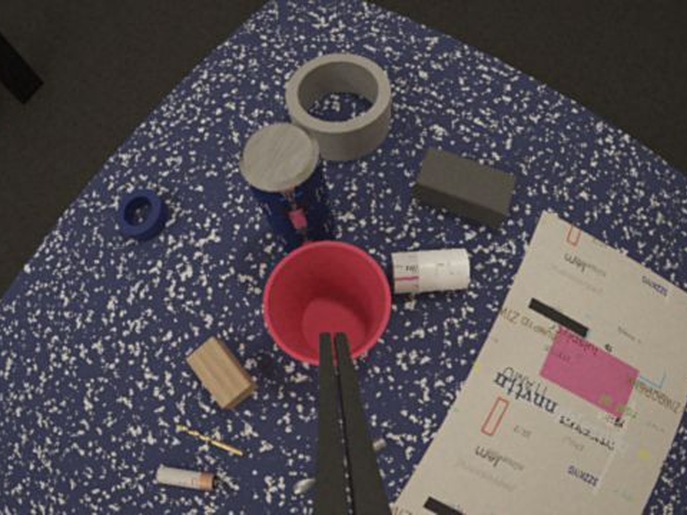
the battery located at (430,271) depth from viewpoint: 35.9cm
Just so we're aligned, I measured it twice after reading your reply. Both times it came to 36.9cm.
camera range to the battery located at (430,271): 36.9cm
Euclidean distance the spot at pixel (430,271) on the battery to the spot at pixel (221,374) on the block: 18.9cm
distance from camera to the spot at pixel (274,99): 48.1cm
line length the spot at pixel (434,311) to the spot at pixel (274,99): 28.2cm
